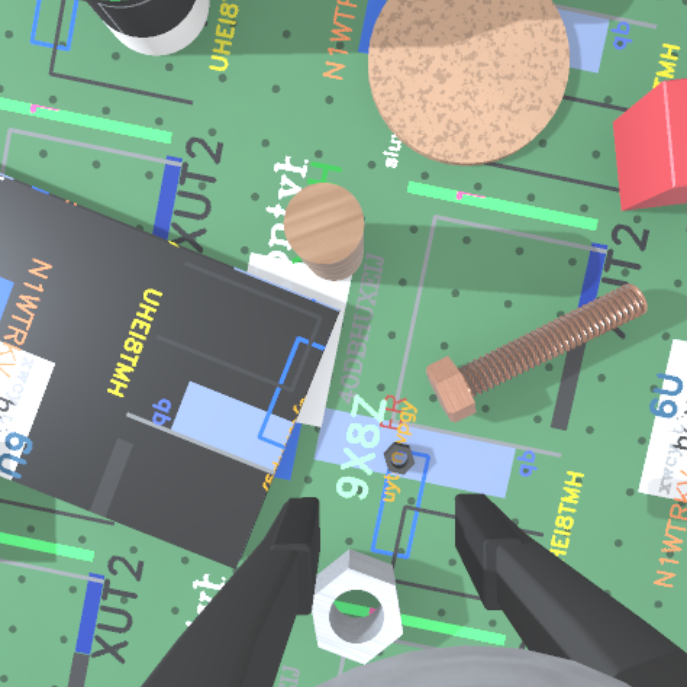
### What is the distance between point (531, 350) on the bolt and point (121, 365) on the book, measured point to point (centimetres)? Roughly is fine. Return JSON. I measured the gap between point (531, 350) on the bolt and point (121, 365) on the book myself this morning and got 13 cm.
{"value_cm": 13}

